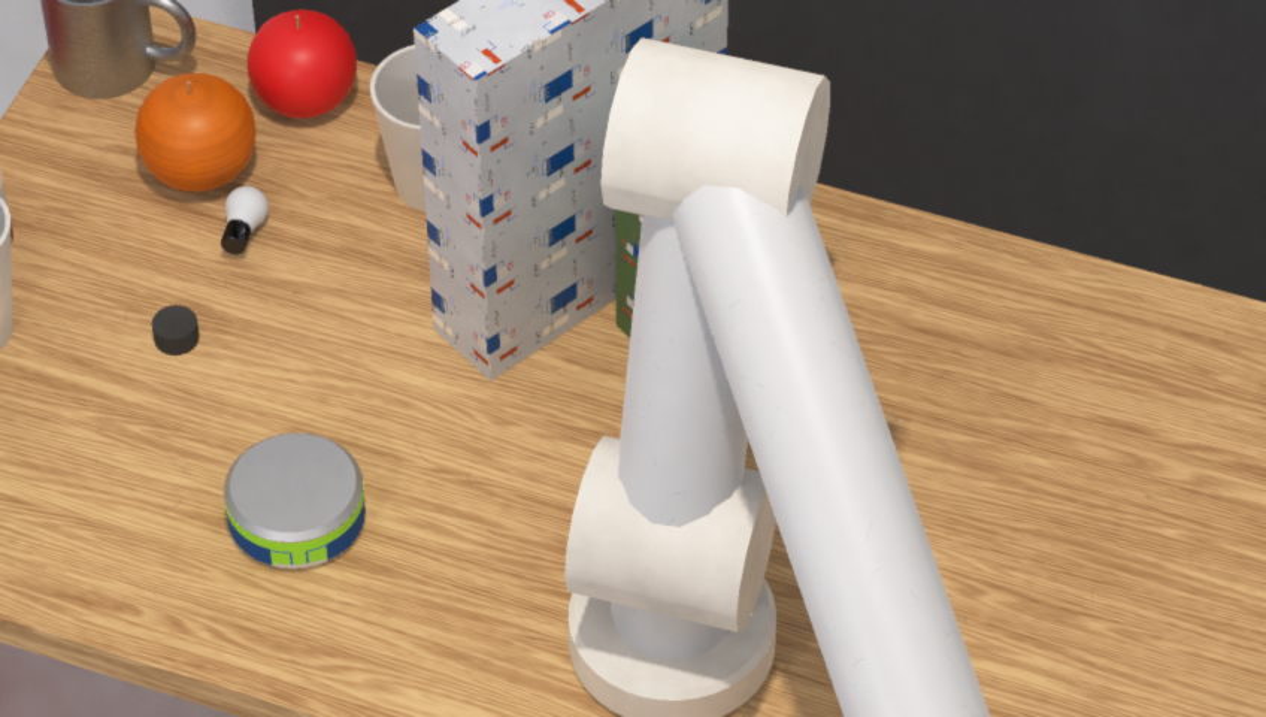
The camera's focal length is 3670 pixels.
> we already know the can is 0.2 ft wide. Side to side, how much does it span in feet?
The can measures 0.2 ft across.
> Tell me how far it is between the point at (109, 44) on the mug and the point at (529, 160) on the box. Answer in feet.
Straight-line distance, the point at (109, 44) on the mug to the point at (529, 160) on the box: 0.9 ft.
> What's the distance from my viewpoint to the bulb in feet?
The depth at the bulb is 5.7 ft.
